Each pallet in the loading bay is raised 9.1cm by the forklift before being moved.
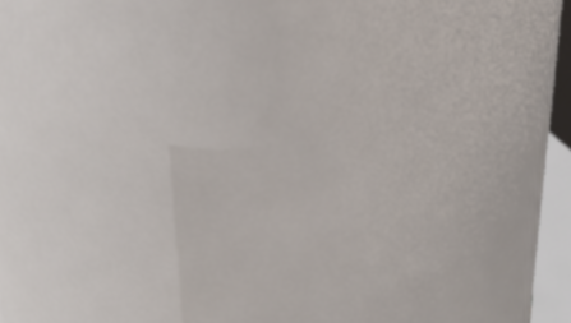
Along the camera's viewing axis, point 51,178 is 30cm out.
